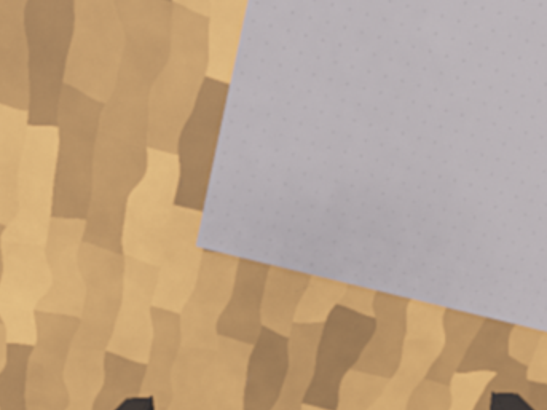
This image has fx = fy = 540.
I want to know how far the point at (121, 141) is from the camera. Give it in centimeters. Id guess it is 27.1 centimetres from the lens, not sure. around 34.3 centimeters
